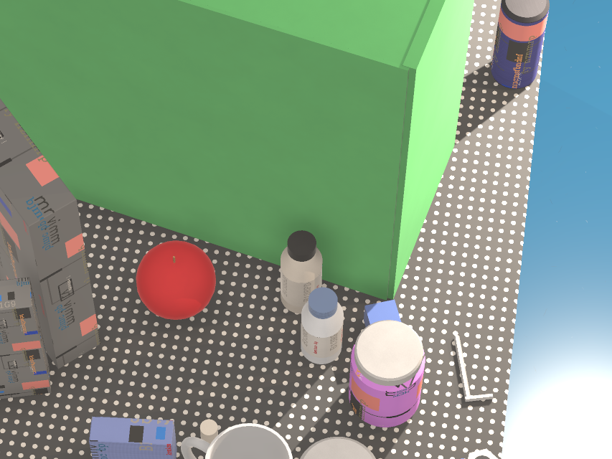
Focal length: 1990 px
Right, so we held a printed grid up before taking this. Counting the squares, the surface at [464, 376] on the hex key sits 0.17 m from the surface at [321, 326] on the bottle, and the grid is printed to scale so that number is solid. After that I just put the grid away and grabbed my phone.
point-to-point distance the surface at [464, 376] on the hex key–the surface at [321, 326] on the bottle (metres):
0.17
